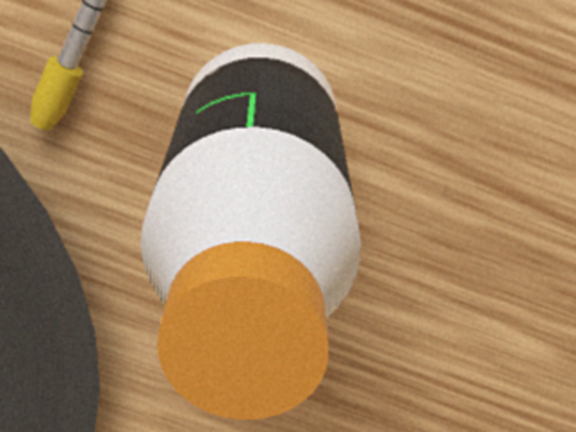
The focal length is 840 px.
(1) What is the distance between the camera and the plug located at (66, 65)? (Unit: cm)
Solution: around 24 cm
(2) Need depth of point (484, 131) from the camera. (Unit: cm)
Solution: around 26 cm
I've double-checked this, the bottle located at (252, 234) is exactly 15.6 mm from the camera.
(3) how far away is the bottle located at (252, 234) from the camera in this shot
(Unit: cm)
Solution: I think there's been a mix-up: it looks like 15.6 cm, not 15.6 mm.
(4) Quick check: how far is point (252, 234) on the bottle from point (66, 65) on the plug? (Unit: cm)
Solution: around 11.3 cm
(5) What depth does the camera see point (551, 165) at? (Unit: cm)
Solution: around 26.5 cm
